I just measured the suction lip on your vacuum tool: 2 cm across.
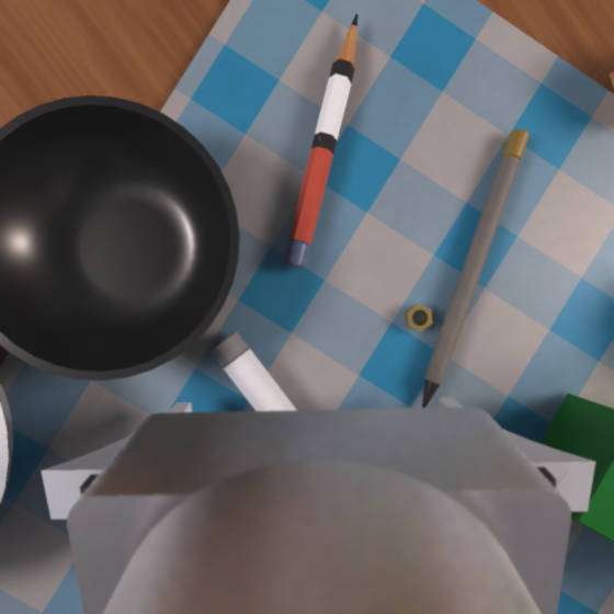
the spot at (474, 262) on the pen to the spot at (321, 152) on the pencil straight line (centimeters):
7.4
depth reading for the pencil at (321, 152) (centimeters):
15
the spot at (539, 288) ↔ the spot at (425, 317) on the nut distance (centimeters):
5.1
